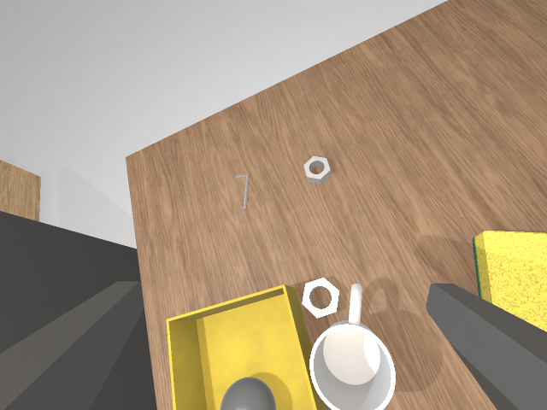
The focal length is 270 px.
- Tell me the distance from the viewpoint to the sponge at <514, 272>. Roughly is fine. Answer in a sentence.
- That's 0.26 m.
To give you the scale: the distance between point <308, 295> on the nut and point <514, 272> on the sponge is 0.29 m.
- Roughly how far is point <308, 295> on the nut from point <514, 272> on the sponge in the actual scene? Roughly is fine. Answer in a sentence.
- The stated value is 0.29 m.
